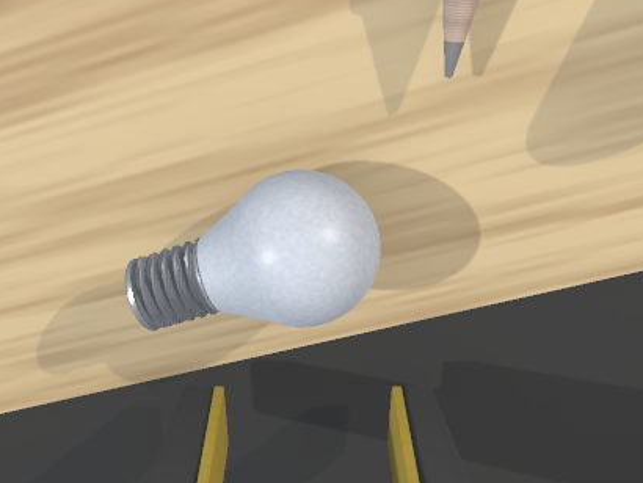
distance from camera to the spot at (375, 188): 107 millimetres
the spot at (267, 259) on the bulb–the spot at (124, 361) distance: 51 millimetres
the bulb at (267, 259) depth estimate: 88 millimetres
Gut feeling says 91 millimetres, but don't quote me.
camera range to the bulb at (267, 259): 88 millimetres
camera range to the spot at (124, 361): 123 millimetres
